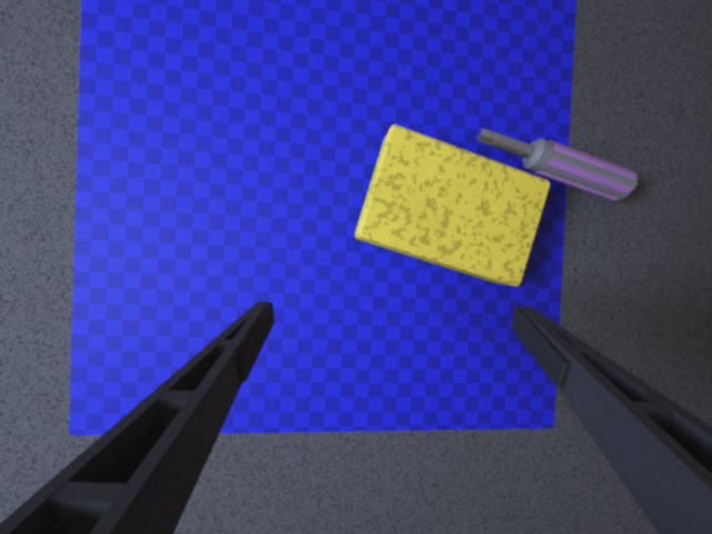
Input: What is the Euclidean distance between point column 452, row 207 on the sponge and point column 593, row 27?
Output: Going straight from point column 452, row 207 on the sponge to point column 593, row 27 covers 18 cm.
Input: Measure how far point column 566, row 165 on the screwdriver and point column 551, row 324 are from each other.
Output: The straight-line distance between point column 566, row 165 on the screwdriver and point column 551, row 324 is 15.5 cm.
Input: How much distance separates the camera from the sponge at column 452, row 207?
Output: The camera is separated from the sponge at column 452, row 207 by 18.8 cm.
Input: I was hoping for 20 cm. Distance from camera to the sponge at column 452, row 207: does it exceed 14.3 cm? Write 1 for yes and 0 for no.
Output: 1
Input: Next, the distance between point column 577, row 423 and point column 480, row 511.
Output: The segment joining point column 577, row 423 and point column 480, row 511 has a length of 9.5 cm.
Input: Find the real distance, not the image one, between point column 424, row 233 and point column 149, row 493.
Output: The 3D distance between point column 424, row 233 and point column 149, row 493 comes to 16.4 cm.
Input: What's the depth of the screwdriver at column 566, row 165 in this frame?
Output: Measured from the camera, the screwdriver at column 566, row 165 is 20.4 cm away.
